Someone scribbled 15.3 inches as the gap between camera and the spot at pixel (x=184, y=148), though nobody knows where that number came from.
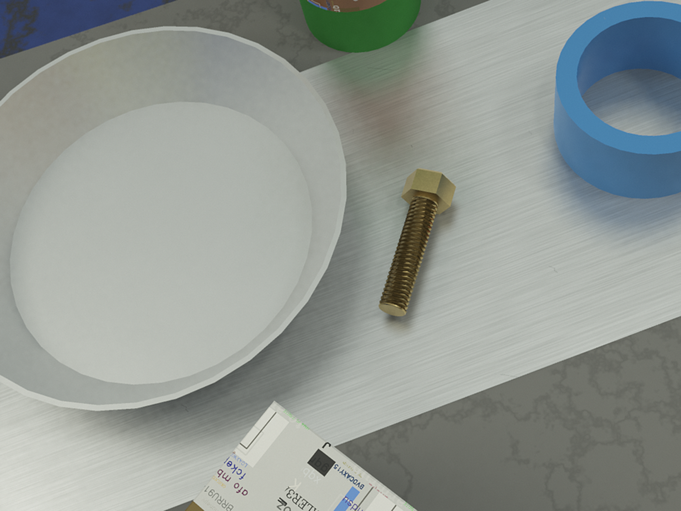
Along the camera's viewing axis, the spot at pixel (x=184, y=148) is 24.2 inches out.
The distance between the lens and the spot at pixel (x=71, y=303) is 22.9 inches.
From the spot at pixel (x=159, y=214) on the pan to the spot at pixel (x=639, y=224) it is 10.9 inches.
